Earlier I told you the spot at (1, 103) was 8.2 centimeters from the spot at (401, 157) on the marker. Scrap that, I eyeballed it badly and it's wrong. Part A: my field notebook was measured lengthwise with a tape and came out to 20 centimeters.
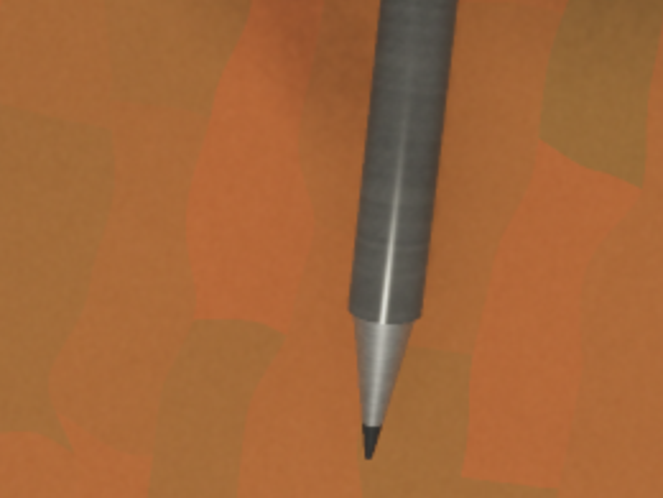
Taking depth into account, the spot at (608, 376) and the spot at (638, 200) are 4.6 centimeters apart.
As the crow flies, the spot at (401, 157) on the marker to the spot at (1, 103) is 10.2 centimeters.
